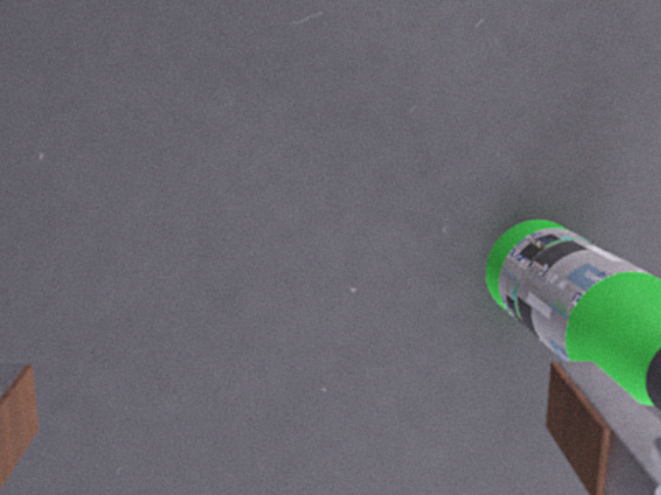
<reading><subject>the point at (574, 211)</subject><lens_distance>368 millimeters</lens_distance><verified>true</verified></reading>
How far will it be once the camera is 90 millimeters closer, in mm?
278 millimeters

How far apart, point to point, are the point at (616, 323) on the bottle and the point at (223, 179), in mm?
162 millimeters

